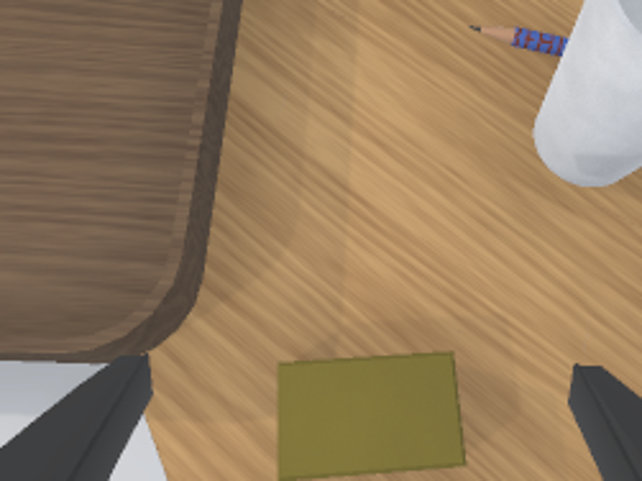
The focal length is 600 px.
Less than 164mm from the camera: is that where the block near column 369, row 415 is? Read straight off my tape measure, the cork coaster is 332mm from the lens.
nope
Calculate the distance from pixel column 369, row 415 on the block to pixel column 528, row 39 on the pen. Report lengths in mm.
195mm
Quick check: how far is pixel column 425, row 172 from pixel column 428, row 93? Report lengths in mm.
43mm
